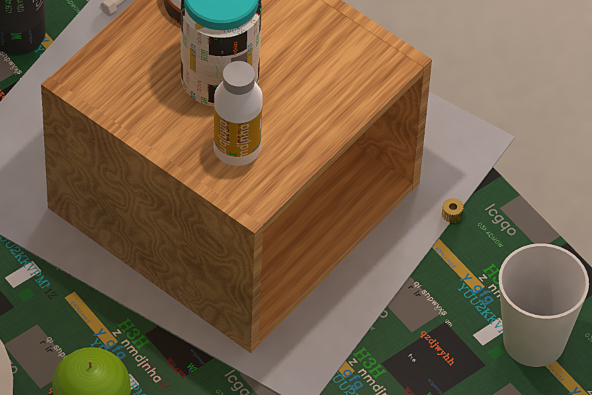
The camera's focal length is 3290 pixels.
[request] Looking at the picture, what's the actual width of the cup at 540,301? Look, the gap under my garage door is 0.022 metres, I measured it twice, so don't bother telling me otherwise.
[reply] 0.08 metres
